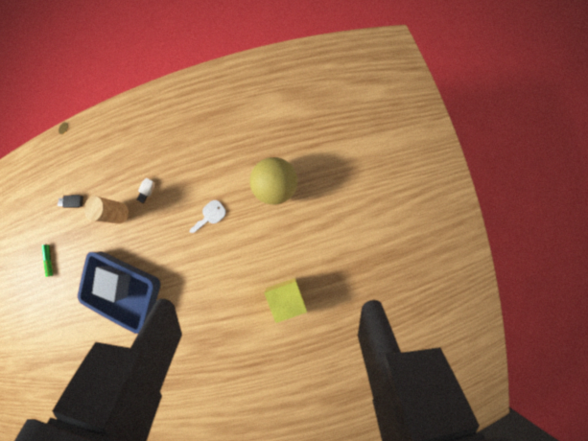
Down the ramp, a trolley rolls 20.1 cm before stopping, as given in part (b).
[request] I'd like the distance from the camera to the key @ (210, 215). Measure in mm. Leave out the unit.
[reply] 380
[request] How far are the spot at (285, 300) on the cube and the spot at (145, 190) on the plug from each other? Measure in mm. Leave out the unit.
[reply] 231
